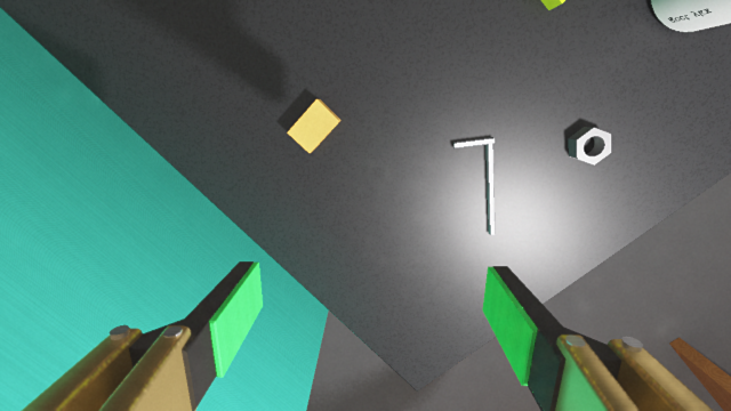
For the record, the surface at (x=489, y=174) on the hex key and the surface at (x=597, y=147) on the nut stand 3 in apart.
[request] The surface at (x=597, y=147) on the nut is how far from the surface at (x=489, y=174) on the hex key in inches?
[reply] 3
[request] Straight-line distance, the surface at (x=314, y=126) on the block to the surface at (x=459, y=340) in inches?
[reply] 8.5
